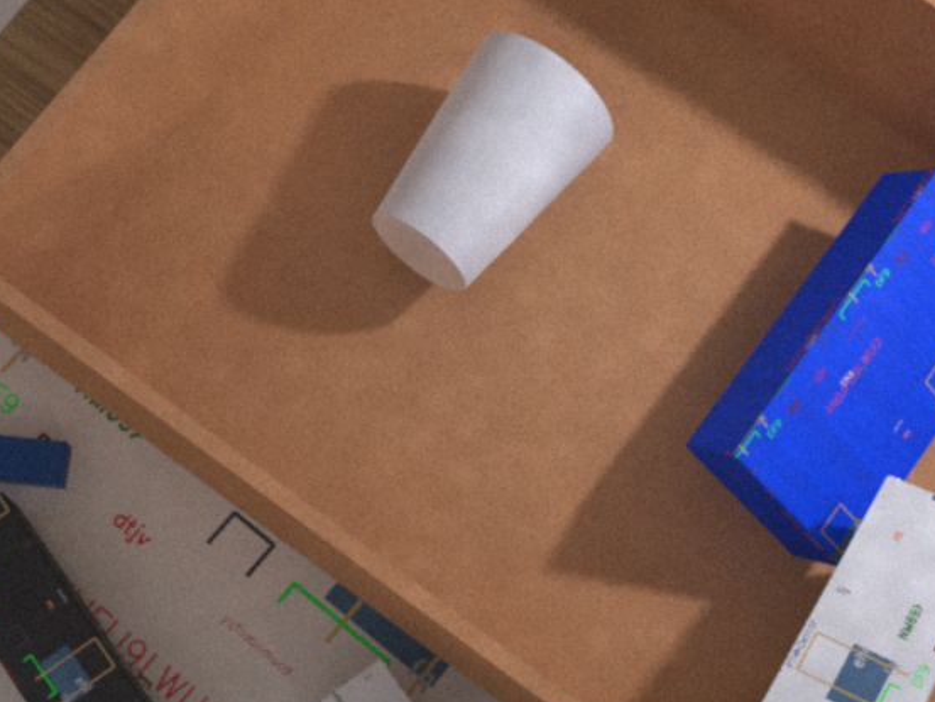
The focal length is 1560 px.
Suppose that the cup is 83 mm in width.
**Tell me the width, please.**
83 mm

